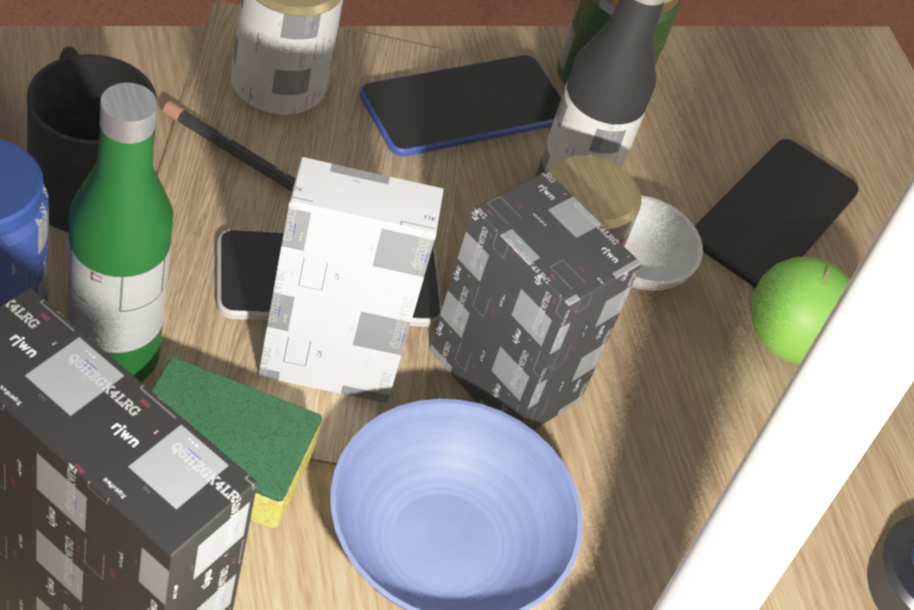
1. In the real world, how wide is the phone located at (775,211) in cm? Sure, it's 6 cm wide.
6 centimetres
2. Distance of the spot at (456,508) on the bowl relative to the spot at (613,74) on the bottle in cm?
23.7 centimetres
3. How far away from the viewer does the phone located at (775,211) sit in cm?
93.9 centimetres
